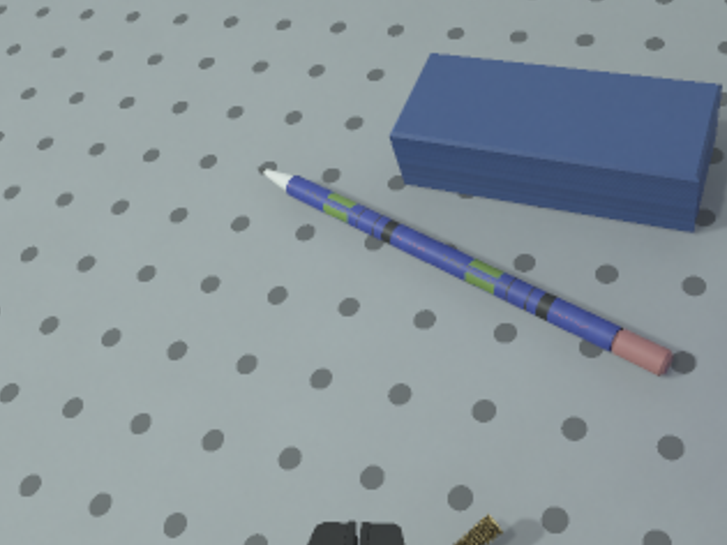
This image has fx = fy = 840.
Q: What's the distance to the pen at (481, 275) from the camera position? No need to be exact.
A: ~0.24 m
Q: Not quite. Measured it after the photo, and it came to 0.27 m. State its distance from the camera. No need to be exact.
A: 0.27 m
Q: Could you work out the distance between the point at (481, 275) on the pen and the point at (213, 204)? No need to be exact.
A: ~0.12 m
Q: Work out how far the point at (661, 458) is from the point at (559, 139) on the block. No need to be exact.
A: ~0.1 m
